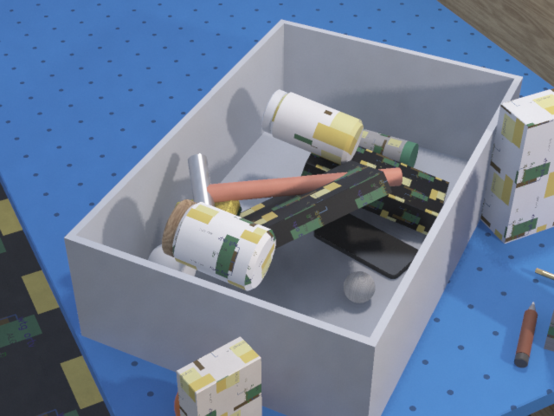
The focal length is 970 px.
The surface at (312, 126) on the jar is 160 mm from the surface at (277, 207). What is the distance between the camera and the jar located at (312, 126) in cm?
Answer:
Around 150.8 centimeters
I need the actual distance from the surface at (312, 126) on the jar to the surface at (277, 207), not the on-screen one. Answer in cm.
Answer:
16 centimeters
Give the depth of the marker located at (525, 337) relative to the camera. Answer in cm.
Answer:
Around 135.9 centimeters
